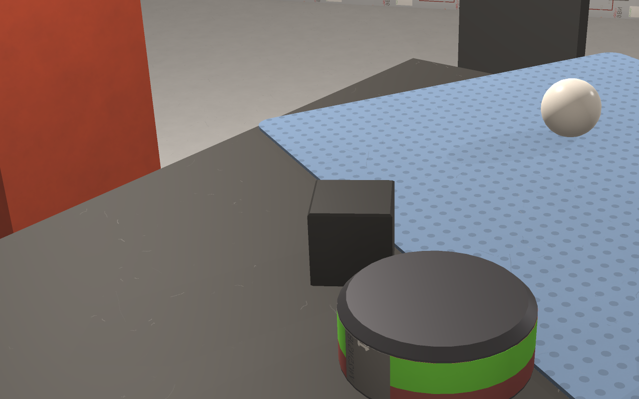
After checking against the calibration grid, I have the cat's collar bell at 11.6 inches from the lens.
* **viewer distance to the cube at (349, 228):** 18.1 inches
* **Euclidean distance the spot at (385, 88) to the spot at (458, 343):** 16.3 inches
